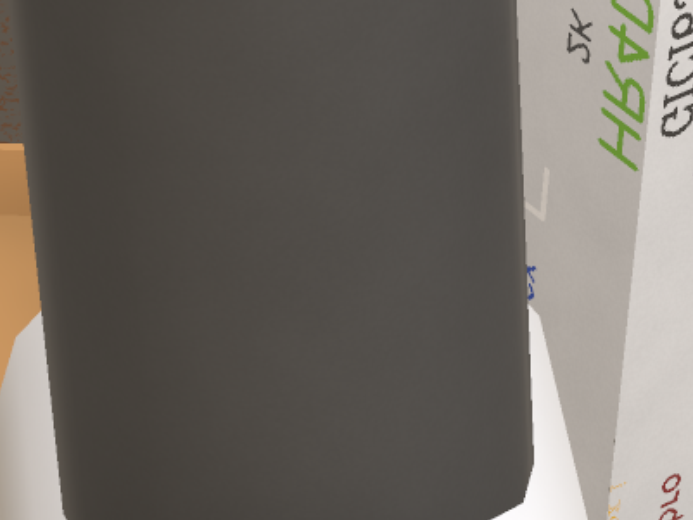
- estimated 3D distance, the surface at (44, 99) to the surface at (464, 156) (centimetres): 5.9
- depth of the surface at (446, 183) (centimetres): 75.1
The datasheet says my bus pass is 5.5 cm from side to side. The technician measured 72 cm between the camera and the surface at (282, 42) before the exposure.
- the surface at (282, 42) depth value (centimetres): 72
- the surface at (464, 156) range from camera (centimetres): 74.7
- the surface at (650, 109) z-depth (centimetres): 96.2
